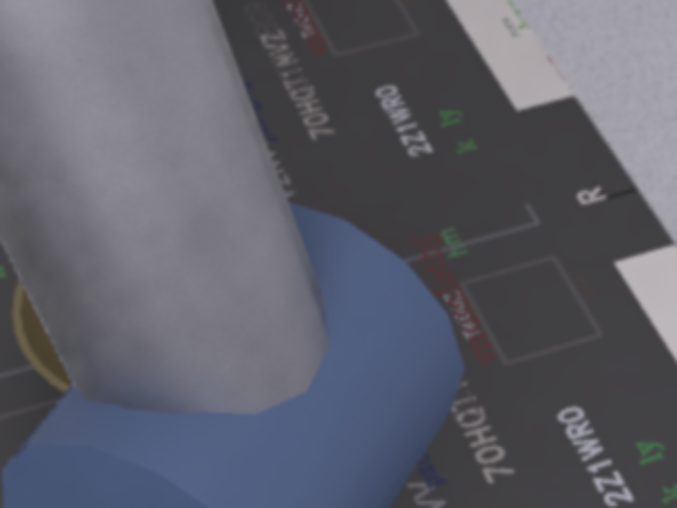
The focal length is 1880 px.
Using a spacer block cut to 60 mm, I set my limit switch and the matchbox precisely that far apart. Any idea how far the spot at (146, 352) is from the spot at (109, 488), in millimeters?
36 millimetres

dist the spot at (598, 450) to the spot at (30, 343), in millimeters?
219 millimetres

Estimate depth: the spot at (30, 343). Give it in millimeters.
723 millimetres

